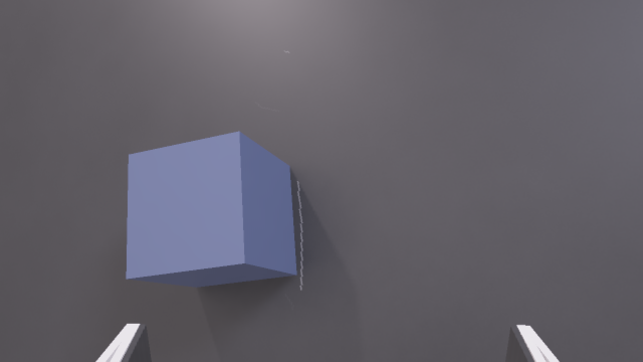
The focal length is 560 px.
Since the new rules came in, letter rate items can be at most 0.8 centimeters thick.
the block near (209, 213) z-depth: 19 centimeters
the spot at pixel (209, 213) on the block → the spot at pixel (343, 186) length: 6 centimeters
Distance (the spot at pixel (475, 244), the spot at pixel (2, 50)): 27.7 centimeters
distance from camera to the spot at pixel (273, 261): 20.3 centimeters
